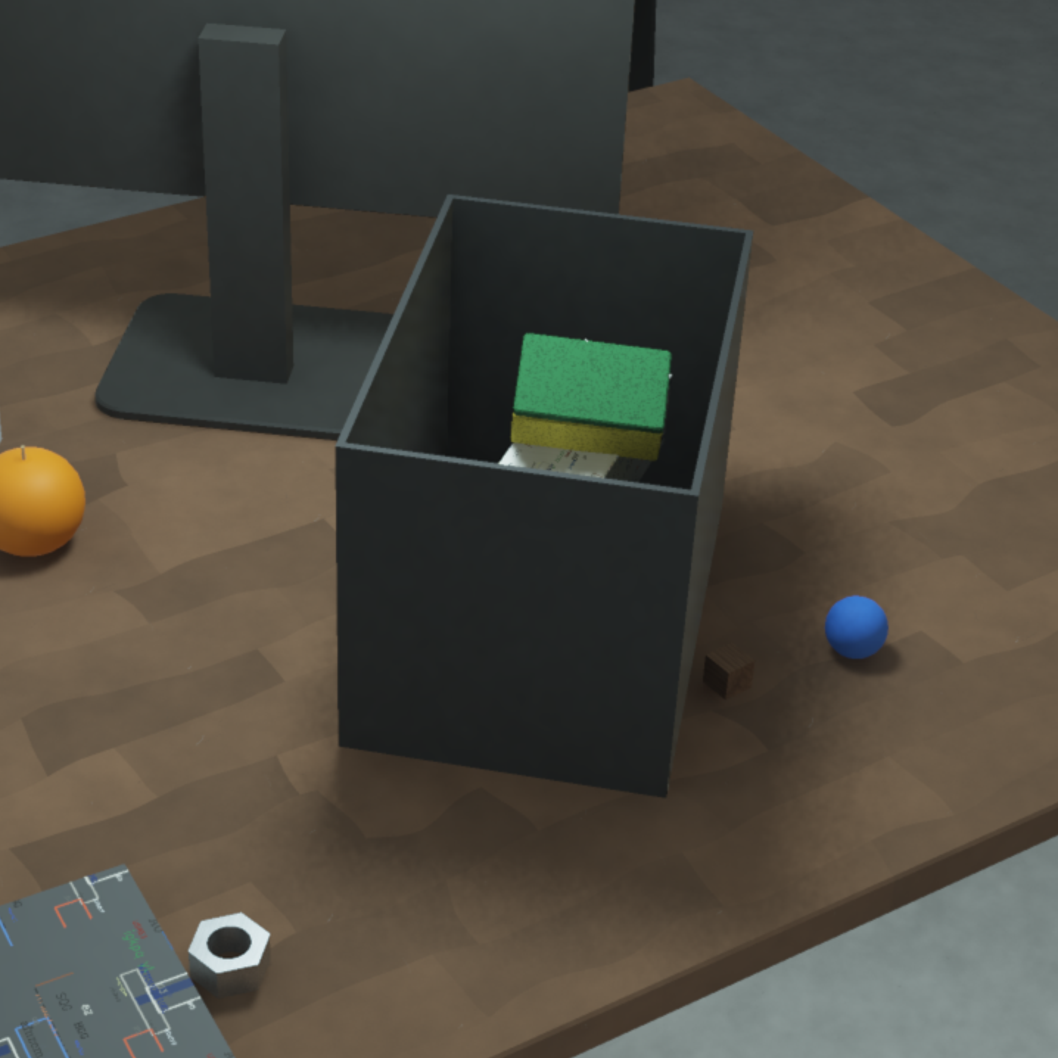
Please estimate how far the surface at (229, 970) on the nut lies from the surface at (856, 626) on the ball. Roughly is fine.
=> 0.47 m
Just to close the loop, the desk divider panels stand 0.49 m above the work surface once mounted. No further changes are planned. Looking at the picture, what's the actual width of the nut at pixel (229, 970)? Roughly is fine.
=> 0.04 m
